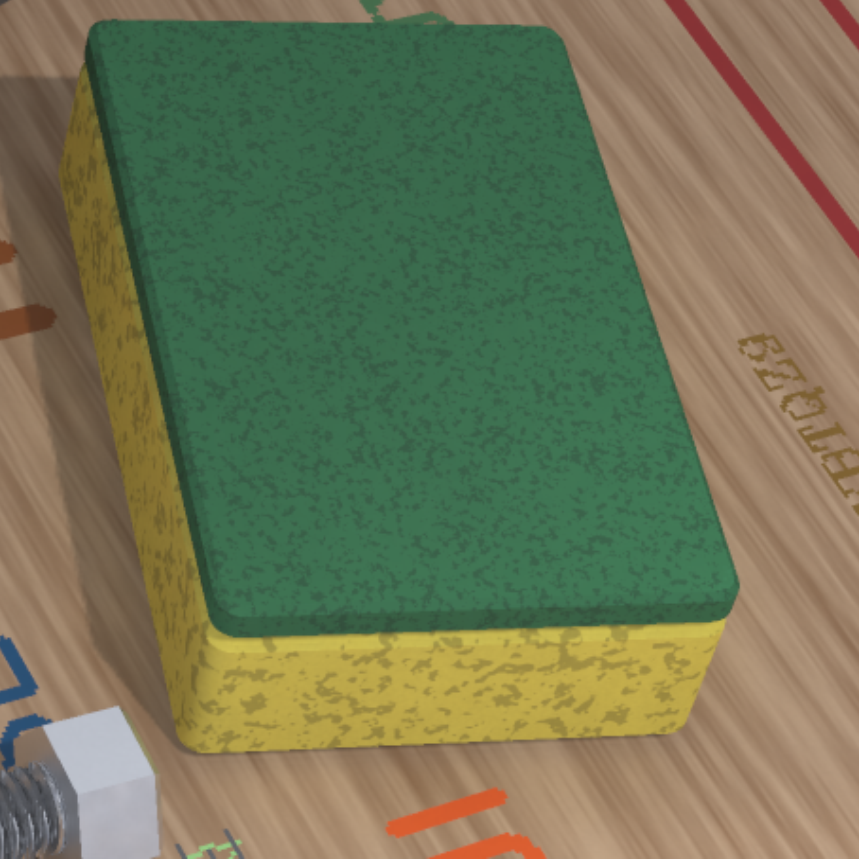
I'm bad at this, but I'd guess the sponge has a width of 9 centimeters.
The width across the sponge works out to 7 centimeters.
